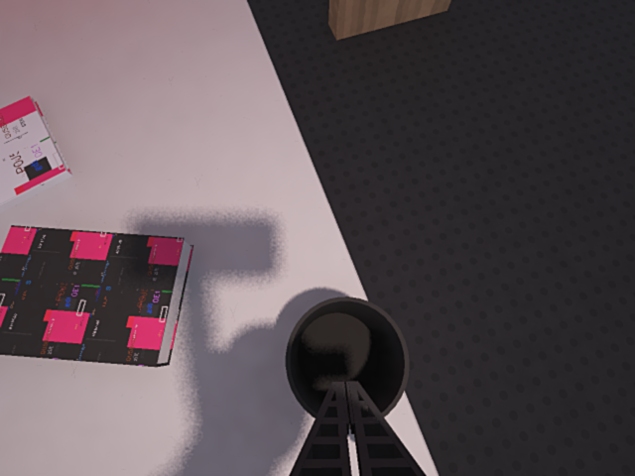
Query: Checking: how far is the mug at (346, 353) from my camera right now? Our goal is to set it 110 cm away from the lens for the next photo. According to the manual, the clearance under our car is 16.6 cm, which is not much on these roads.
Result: approx. 30 cm
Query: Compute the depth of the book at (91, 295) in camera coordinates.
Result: approx. 29.4 cm
